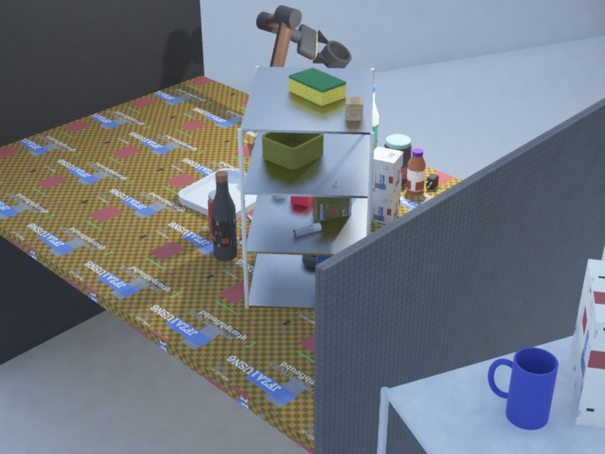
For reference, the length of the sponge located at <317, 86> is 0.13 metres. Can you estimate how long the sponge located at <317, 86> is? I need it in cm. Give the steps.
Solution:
True size ≈ 13.0 cm (from the question)
There's nothing to calculate: the length is 13.0 cm.
